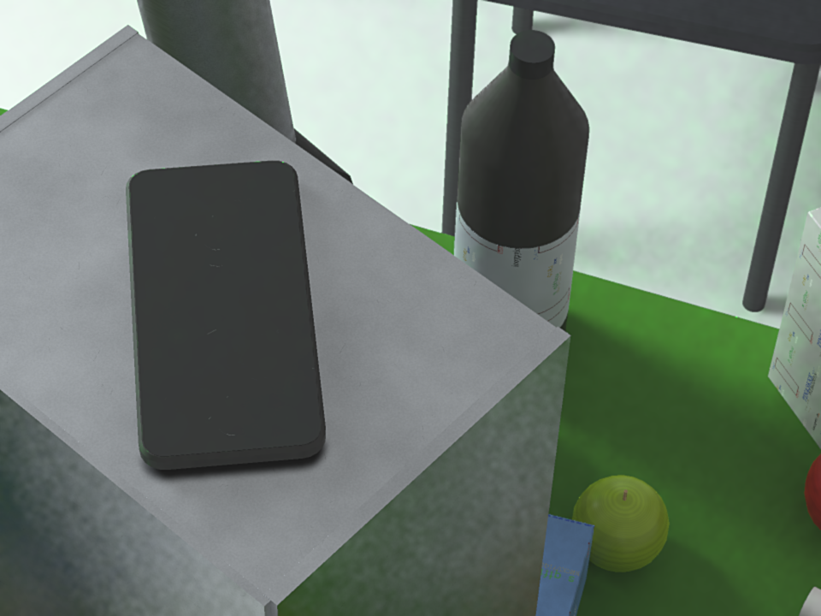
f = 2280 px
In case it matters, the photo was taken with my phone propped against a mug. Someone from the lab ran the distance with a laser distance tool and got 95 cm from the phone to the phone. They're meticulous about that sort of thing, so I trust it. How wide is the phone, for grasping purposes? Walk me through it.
Distance from the camera ≈ 95.0 cm (given)
Endpoints: (132, 321), (311, 306)
Size in the image = √((311 − 132)² + (321 − 306)²) = 180 px
Physical size = distance from the camera × size in the image ÷ focal length = 95.0 × 180 ÷ 2280 = 7.5 cm
